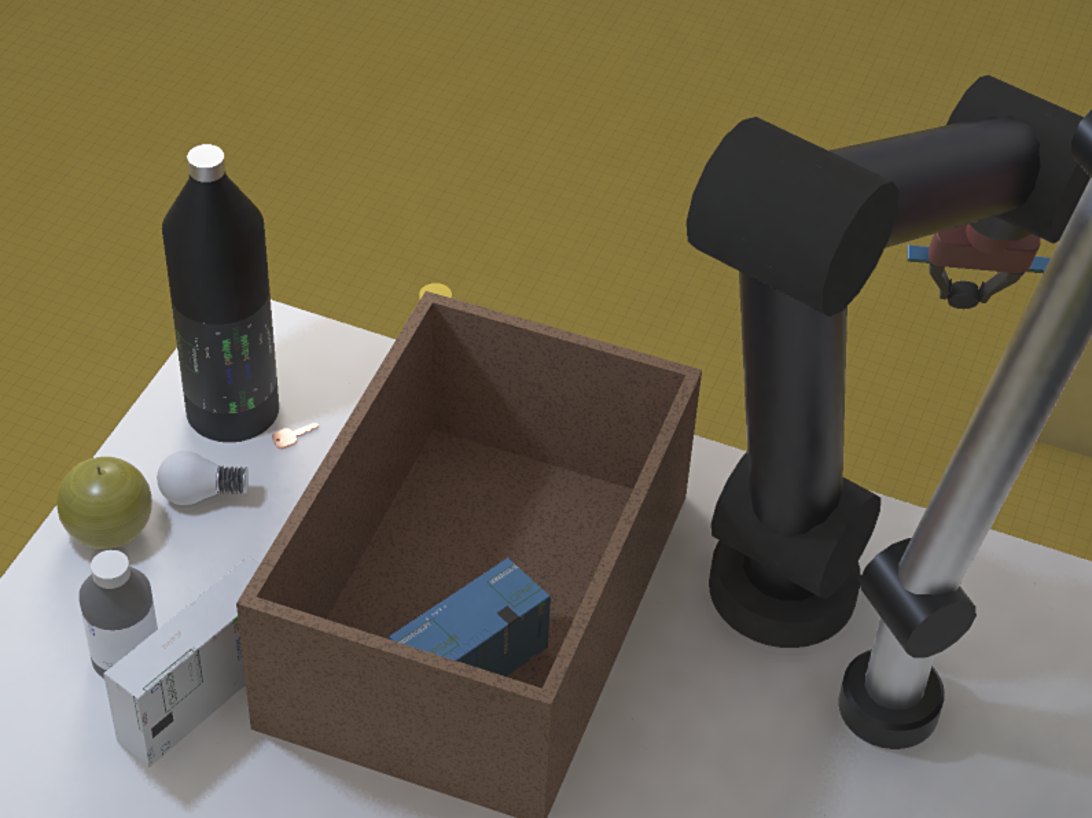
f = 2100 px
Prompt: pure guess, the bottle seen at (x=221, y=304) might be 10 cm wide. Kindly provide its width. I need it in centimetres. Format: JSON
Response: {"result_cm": 8}

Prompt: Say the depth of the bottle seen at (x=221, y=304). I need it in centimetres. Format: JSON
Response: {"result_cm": 184}

